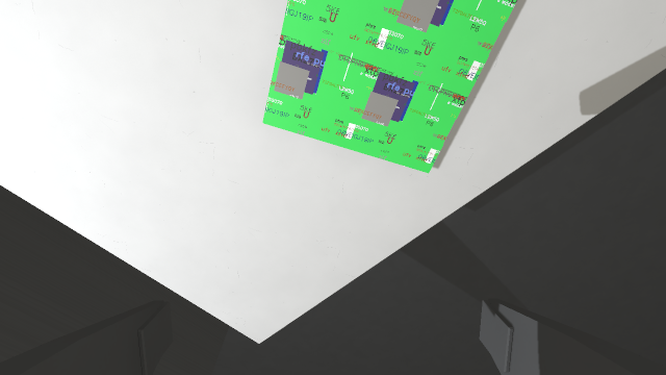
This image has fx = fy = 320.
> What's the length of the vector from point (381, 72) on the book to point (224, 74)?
~12.6 centimetres
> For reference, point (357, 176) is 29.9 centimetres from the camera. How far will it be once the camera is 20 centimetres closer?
9.9 centimetres
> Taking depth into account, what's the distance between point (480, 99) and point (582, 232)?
~128.4 centimetres
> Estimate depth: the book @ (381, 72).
~24.4 centimetres
